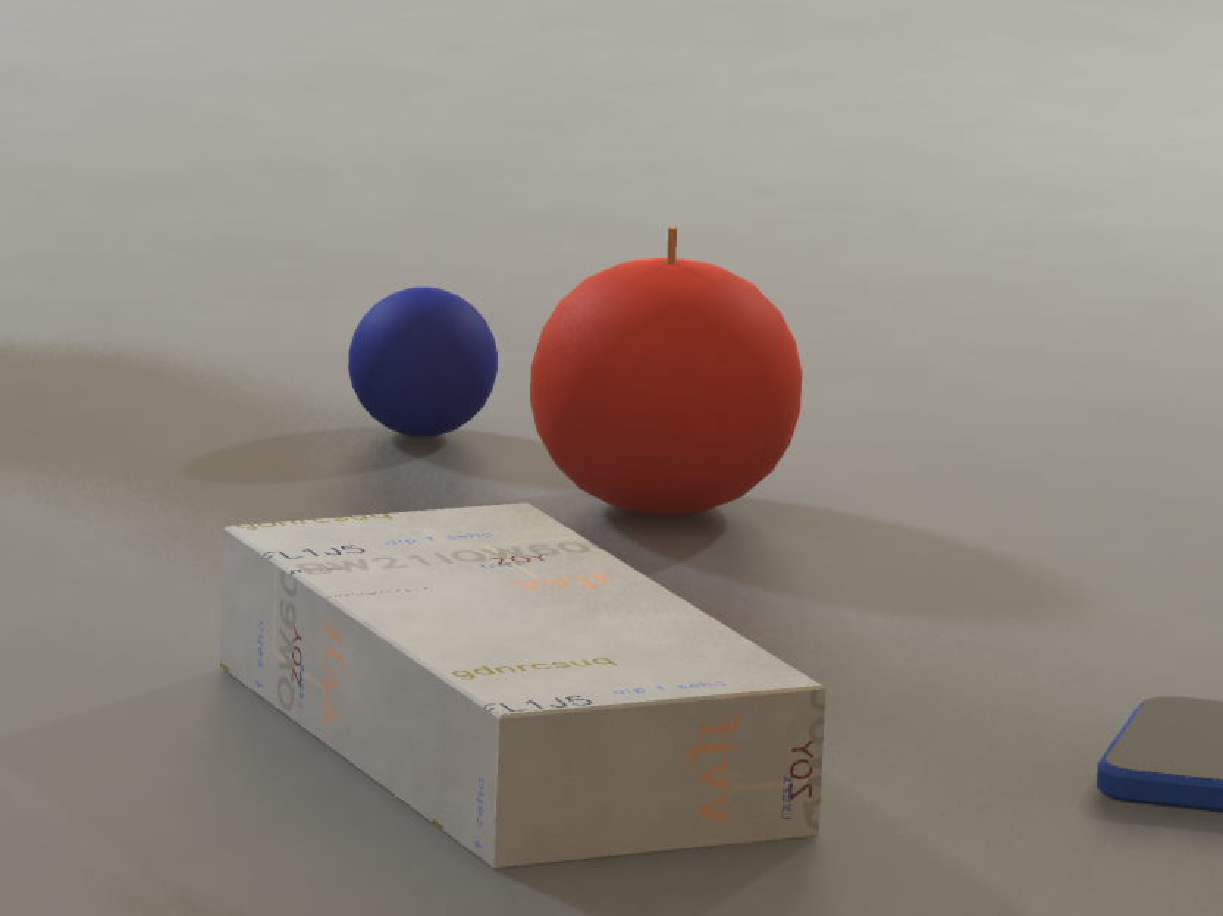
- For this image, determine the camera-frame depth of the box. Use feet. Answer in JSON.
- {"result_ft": 5.6}
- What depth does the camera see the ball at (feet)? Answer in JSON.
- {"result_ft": 6.8}
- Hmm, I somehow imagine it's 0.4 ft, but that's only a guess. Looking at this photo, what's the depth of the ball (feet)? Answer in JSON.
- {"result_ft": 6.8}
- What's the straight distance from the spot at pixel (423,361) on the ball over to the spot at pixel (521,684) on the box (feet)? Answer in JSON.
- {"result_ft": 1.2}
